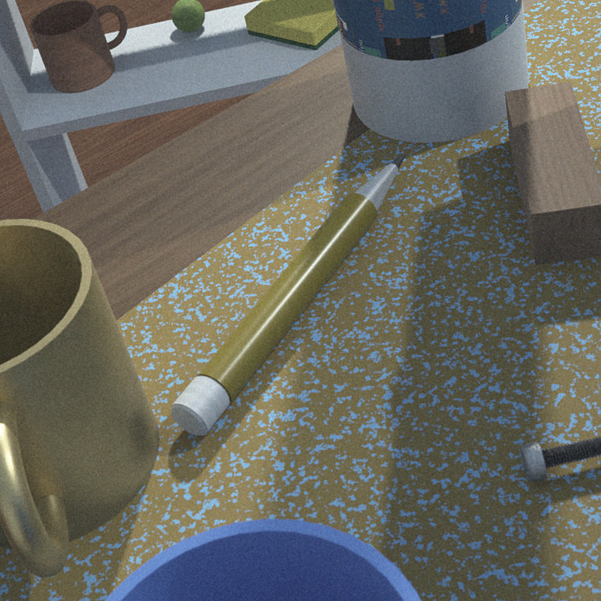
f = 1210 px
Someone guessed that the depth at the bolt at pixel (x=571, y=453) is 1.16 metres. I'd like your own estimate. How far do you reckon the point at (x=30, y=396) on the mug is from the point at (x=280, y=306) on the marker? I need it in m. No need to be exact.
roughly 0.11 metres

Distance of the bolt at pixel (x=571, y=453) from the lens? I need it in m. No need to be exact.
roughly 0.36 metres

